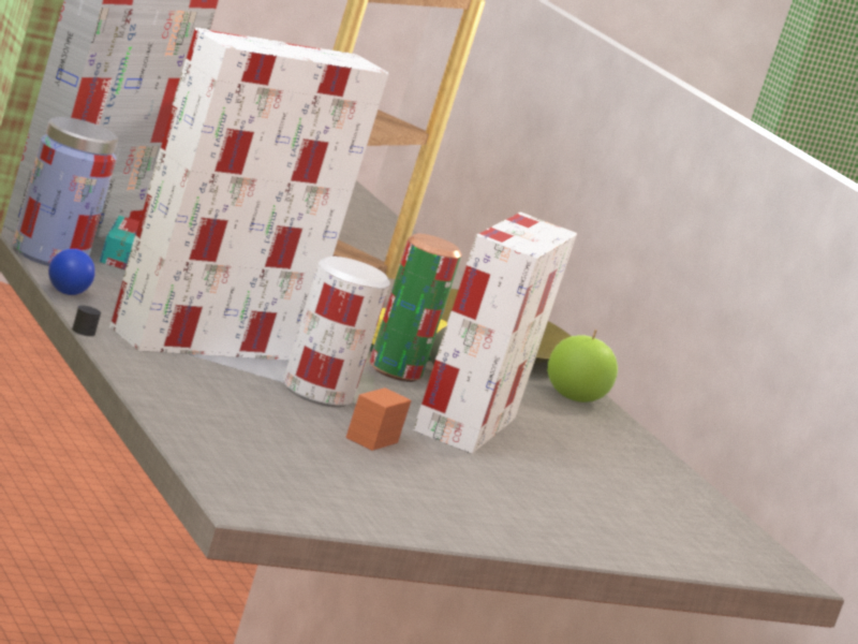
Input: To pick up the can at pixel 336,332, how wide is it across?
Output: Approximately 6 cm.
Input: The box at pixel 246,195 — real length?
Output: Approximately 29 cm.
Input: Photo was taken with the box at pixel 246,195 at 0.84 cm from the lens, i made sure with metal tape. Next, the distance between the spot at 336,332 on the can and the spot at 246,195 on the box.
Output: My estimate is 15 cm.
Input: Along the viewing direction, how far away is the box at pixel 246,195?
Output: I think there's been a mix-up: it looks like 221 cm, not 0.84 cm.
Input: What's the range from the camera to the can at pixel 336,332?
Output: Somewhere near 220 cm.
